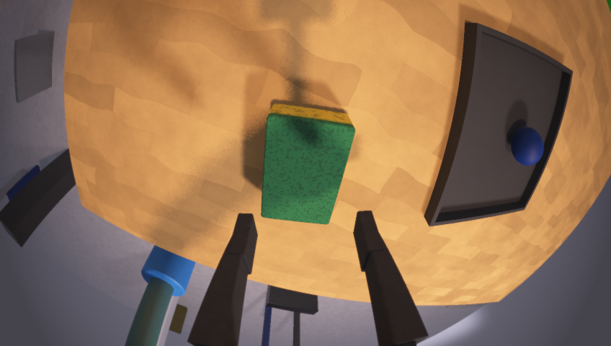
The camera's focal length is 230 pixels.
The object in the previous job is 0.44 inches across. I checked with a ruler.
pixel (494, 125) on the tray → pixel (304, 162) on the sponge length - 8 inches
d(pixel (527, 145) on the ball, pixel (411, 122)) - 5 inches
